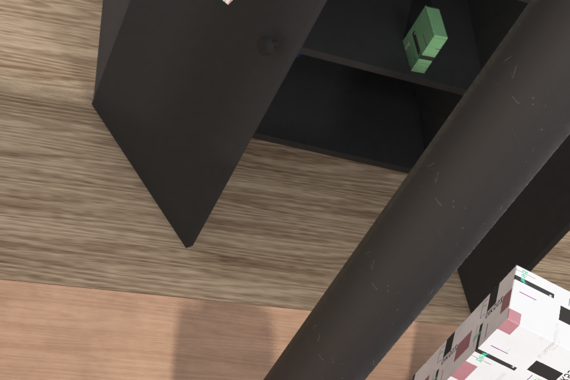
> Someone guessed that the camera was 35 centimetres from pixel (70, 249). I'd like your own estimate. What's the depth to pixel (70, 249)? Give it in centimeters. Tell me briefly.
About 183.7 centimetres.
